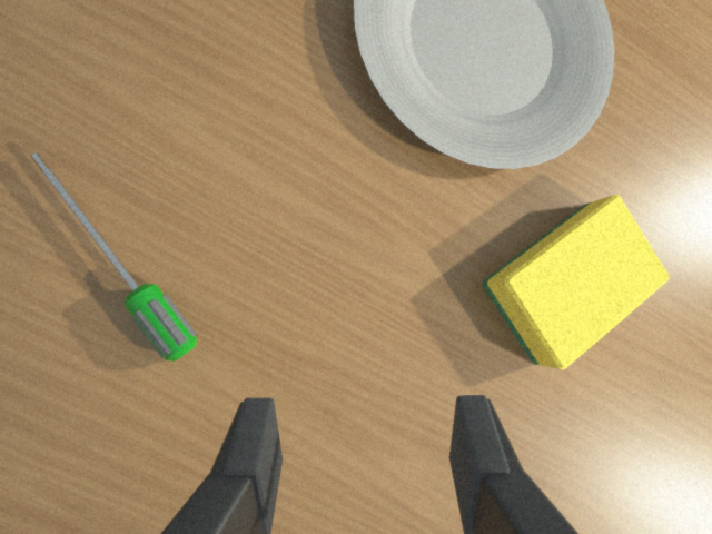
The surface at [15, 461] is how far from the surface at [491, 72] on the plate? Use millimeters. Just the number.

340

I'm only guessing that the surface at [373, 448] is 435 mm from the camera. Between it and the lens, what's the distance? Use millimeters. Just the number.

265

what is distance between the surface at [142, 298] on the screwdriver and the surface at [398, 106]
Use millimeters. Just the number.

174

